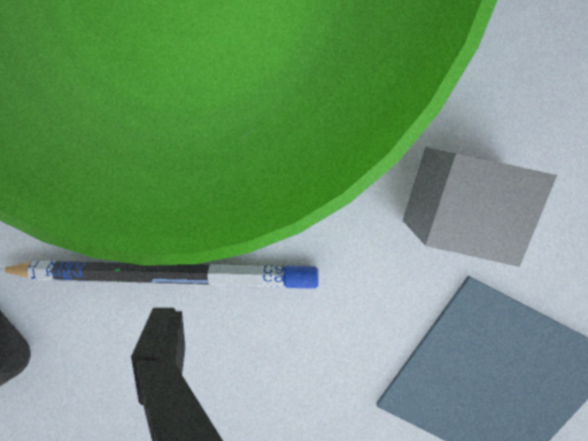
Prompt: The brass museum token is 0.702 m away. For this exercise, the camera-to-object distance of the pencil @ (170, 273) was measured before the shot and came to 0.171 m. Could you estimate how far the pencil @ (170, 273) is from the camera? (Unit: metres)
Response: 0.171 m.

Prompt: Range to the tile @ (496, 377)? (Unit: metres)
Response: 0.186 m.

